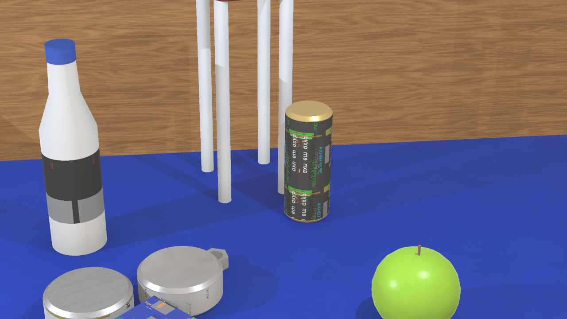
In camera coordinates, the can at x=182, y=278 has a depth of 908 millimetres.
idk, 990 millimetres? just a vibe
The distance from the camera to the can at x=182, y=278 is 908 millimetres.
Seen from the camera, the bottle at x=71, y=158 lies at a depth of 957 millimetres.
